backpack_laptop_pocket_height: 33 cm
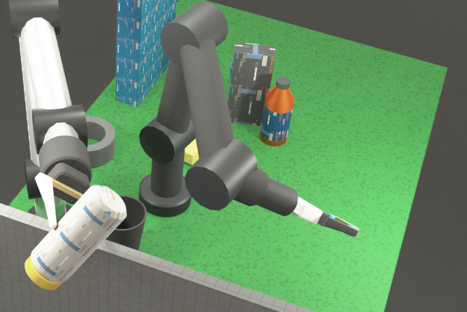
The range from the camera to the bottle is 174.5 cm.
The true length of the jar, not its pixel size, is 16.2 cm.
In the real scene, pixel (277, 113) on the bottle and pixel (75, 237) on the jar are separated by 77.4 cm, point to point.
